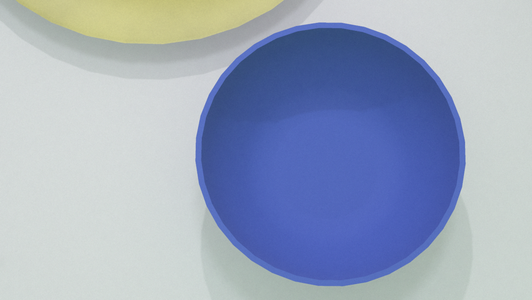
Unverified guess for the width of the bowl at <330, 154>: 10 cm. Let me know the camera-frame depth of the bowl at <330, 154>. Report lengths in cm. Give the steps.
True span: about 13.7 cm
Edges: (195, 154), (465, 154)
Apparent span = 465 - 195 = 270 px
Focal length: about 1200 px
Depth = focal length * true span / apparent span = 1200 * 13.7 / 270 = 60.9 cm
